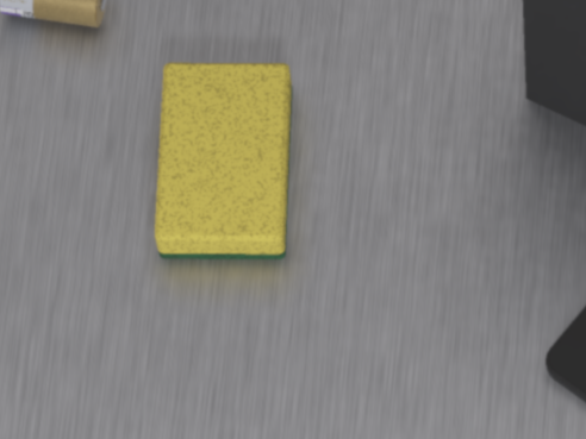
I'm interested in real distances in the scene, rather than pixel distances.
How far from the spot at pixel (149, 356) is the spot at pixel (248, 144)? ~12 cm
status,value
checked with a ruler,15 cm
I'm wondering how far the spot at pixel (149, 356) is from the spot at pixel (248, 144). 15 cm
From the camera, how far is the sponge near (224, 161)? ~279 cm
